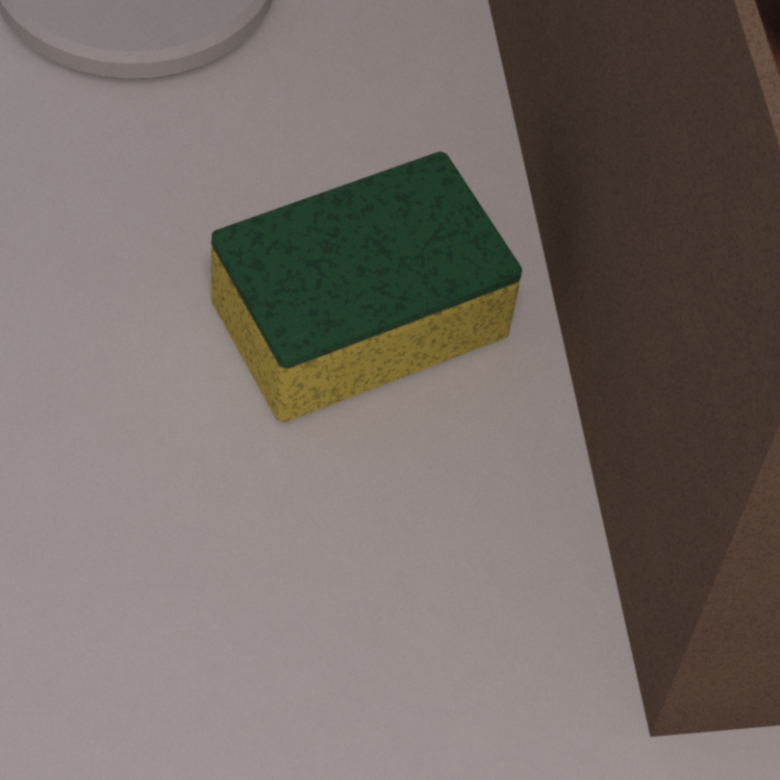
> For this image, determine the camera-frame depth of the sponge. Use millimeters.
672 mm
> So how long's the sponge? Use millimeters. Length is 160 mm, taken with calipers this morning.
160 mm
